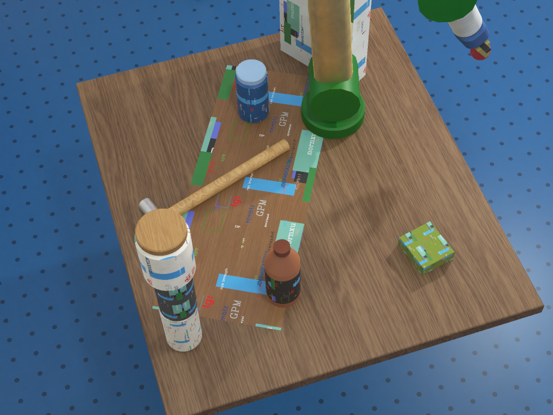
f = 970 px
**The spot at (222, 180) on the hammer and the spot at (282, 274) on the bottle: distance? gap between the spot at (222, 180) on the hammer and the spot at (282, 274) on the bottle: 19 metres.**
Roughly 0.32 metres. The 19 metres figure must have the wrong number or unit.

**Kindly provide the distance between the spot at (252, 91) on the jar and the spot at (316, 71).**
0.14 metres

